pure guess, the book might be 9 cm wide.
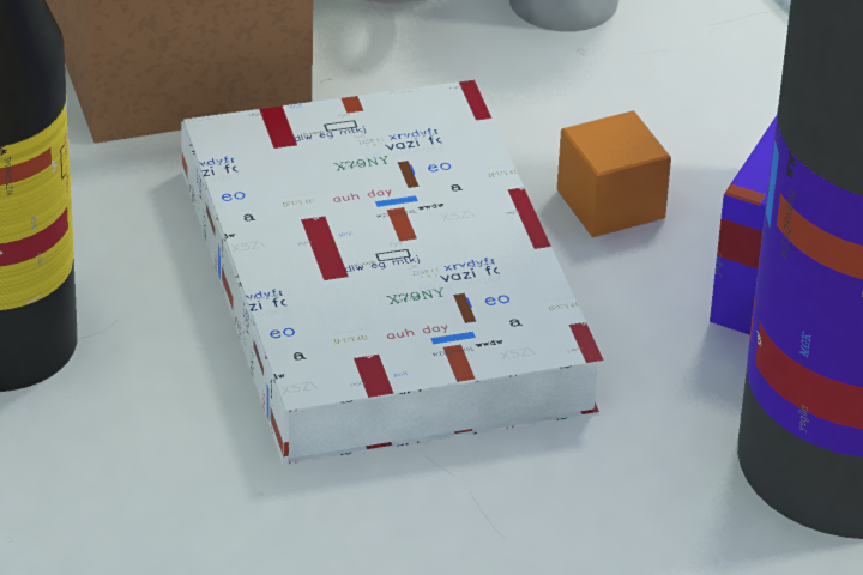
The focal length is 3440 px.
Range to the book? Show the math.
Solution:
Real size: about 12.6 cm
Edge pixels: (224, 293), (548, 241)
Size in the image = sqrt((548 - 224)^2 + (293 - 241)^2) = 328 px
Depth = focal length * real size / size in the image = 3440 * 12.6 / 328 = 132.1 cm
